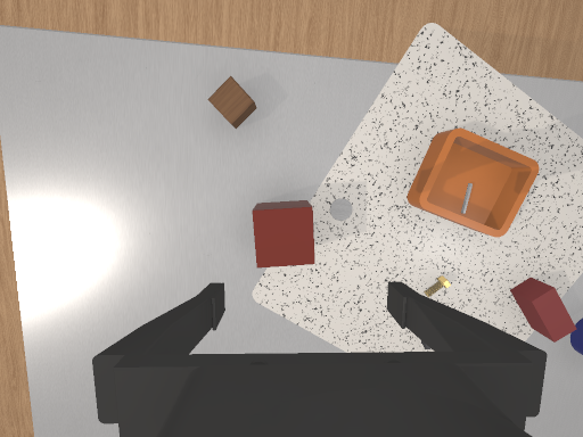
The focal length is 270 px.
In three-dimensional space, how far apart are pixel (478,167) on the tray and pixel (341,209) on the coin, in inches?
Roughly 5.7 inches.

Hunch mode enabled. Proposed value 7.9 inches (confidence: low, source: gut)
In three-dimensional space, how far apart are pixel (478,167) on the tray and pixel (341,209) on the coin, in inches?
5.7 inches

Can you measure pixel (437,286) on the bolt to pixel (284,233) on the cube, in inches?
~7.2 inches

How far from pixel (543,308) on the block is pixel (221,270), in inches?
Around 13.2 inches, point to point.

